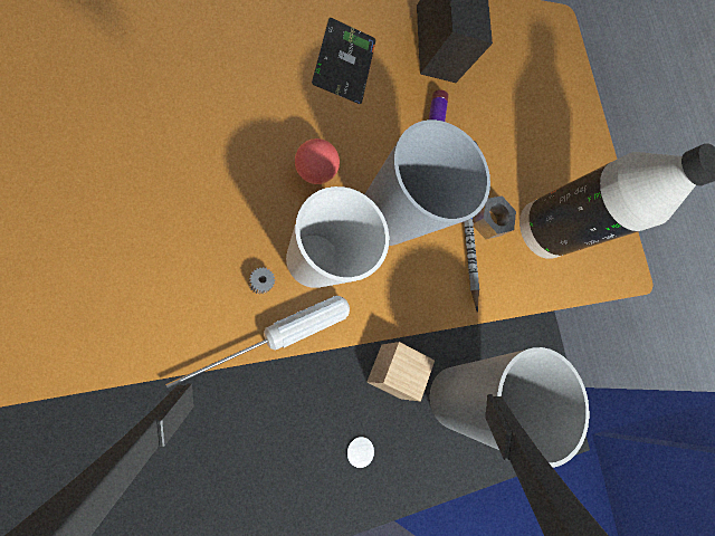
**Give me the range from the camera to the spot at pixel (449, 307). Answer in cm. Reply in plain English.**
The depth at the spot at pixel (449, 307) is 43.2 centimetres.

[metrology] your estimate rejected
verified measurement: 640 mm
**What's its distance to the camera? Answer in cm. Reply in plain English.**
The distance between the lens and the spot at pixel (449, 307) is 64 centimetres.

